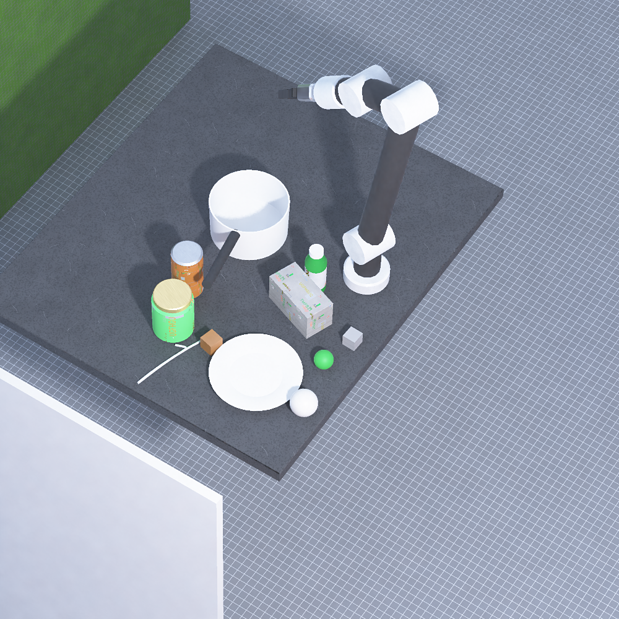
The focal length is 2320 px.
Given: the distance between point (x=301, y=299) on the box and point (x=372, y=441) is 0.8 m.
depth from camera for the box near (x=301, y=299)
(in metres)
Depth: 3.9 m.
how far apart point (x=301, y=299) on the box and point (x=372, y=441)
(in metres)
Straight line: 0.8 m.
